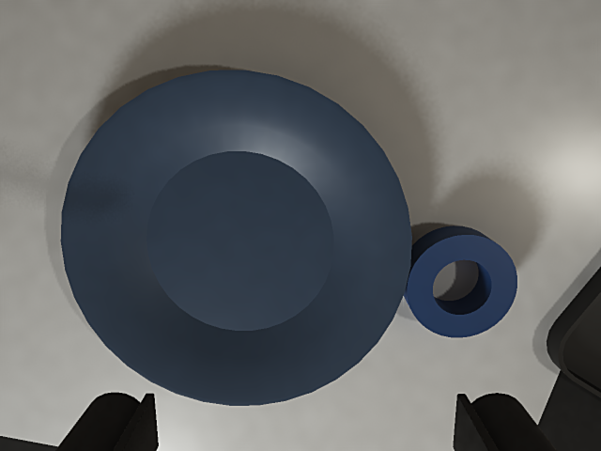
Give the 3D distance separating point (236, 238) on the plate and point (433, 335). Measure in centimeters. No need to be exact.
Approx. 13 cm.
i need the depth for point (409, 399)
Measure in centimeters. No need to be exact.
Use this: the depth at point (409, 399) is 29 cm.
29 cm.
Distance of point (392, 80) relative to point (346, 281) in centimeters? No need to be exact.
Approx. 11 cm.
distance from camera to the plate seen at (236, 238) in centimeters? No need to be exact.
Approx. 26 cm.
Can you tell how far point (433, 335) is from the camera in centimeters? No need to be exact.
Approx. 28 cm.
